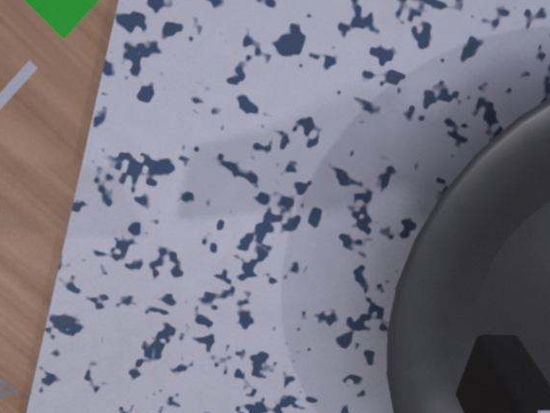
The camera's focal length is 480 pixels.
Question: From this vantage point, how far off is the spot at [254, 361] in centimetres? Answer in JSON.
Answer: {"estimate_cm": 17.3}

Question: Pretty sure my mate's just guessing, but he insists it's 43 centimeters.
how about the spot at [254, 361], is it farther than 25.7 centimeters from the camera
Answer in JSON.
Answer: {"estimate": false}

